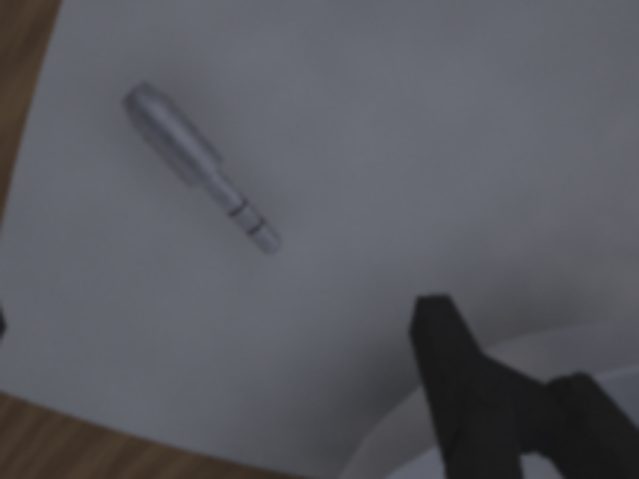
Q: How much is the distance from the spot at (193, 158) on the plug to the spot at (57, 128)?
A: The vector from the spot at (193, 158) on the plug to the spot at (57, 128) has a length of 40 millimeters.
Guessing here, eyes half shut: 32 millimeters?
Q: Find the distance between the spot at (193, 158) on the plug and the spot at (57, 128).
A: The segment joining the spot at (193, 158) on the plug and the spot at (57, 128) has a length of 40 millimeters.
